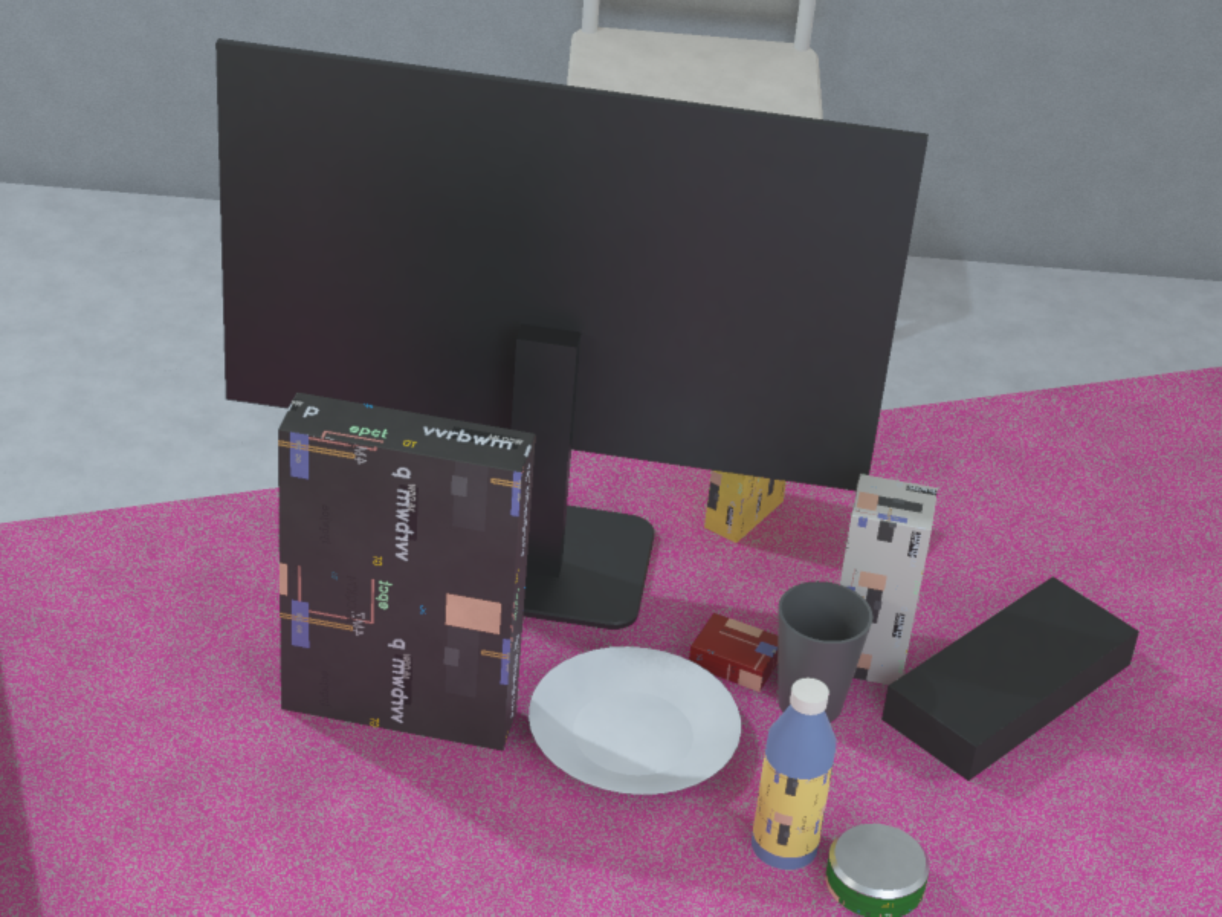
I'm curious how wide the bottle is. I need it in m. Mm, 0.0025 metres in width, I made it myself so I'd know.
About 0.06 metres, going by the photo. Is 0.0025 metres a typo?

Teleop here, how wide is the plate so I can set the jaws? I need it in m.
Approx. 0.19 metres

